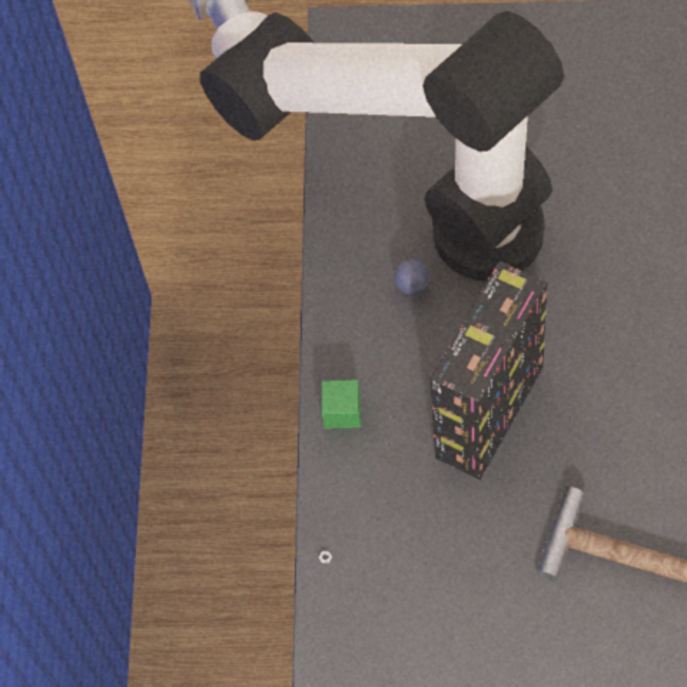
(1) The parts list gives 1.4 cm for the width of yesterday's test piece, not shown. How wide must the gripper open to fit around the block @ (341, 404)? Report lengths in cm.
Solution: 4 cm
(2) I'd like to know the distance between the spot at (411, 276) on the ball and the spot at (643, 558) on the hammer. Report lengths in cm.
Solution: 45 cm
